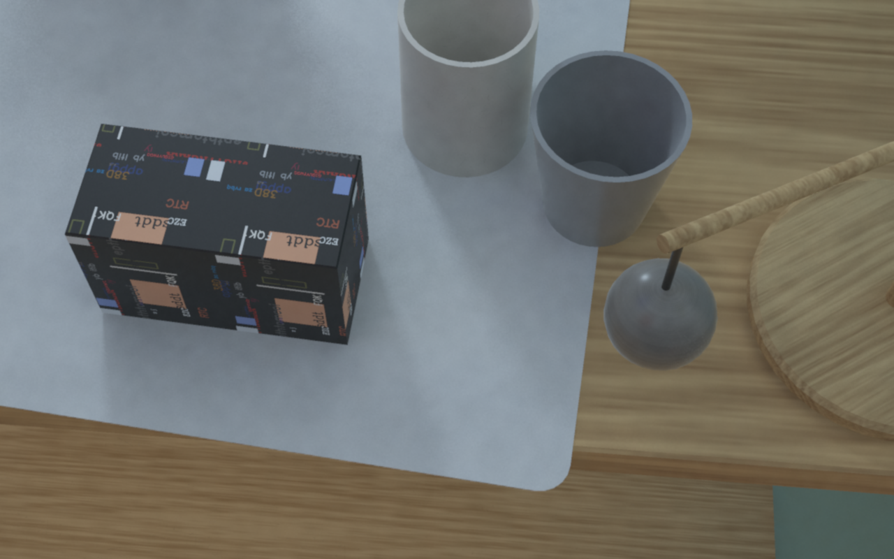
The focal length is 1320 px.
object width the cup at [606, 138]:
0.075m
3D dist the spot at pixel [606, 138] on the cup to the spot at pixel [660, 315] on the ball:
0.242m
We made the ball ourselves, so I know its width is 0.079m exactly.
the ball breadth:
0.079m
